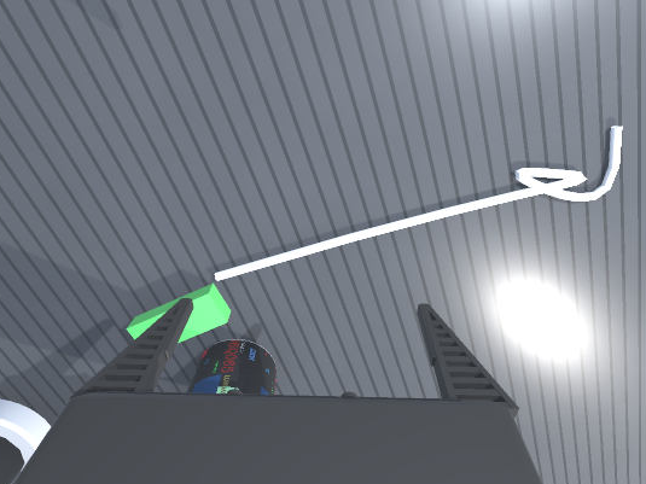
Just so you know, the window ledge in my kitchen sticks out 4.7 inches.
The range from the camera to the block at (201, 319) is 11 inches.
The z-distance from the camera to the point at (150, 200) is 10.3 inches.
